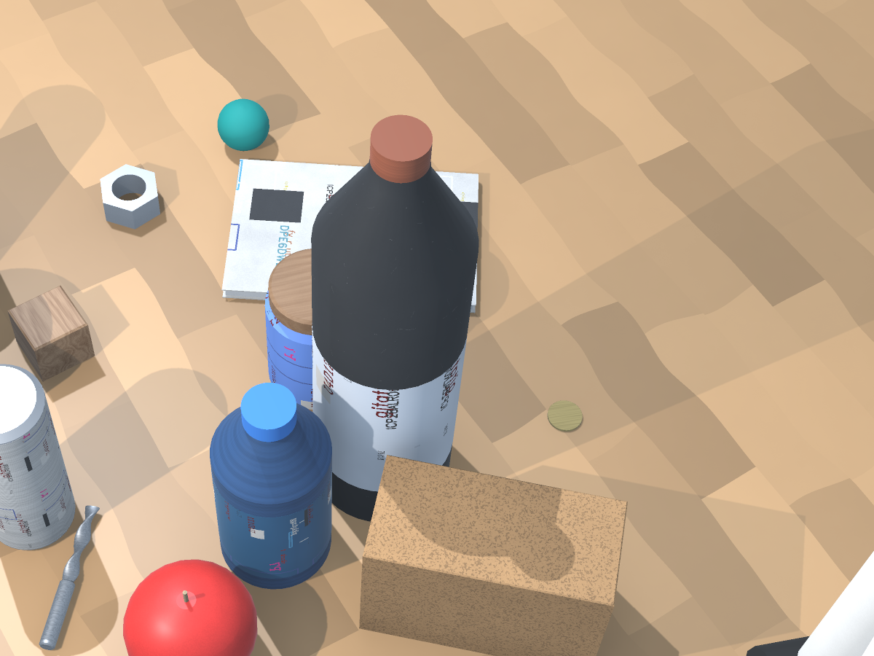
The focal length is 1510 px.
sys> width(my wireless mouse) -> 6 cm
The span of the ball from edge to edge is 3.8 cm.
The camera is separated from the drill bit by 90.9 cm.
